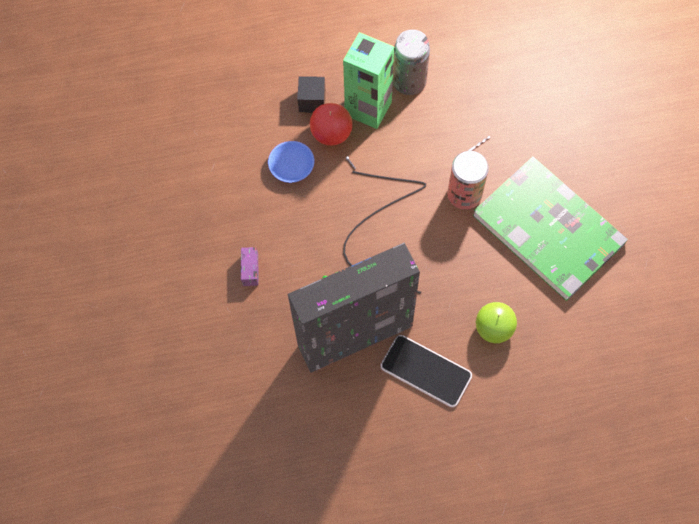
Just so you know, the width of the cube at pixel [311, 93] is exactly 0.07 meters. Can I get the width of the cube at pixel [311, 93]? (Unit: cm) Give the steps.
Physical size: about 7.0 cm (your figure)
There's nothing to calculate: the width is 7.0 cm.
